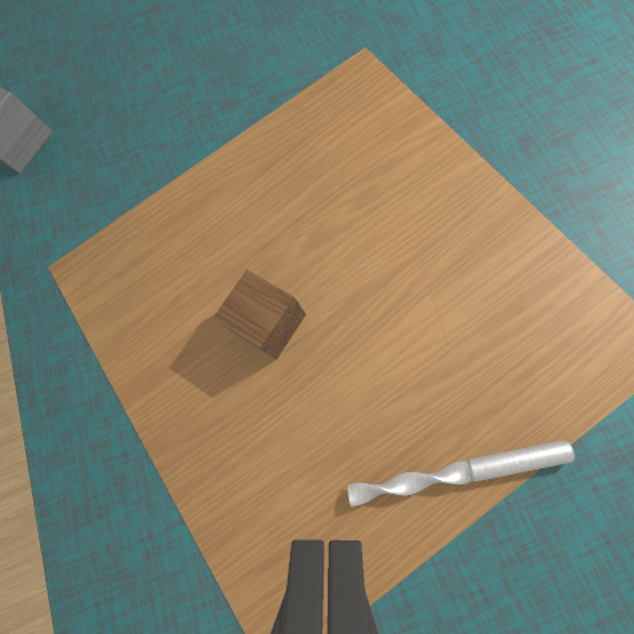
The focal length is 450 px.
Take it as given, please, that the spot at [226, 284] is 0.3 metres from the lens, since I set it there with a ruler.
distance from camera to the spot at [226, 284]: 0.3 metres
